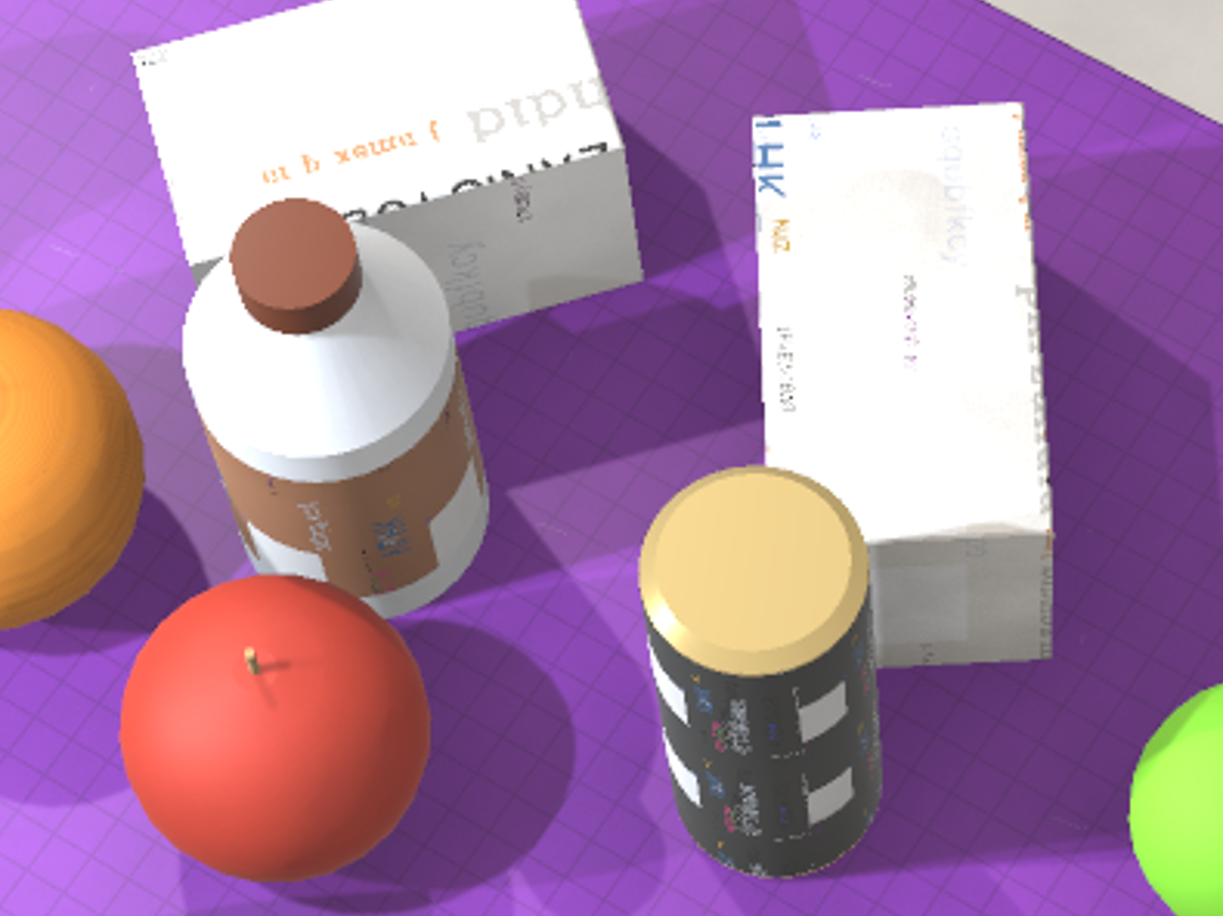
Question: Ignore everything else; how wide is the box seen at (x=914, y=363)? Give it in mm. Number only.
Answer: 68

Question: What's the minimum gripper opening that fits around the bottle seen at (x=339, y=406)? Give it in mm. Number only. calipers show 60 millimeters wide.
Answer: 60

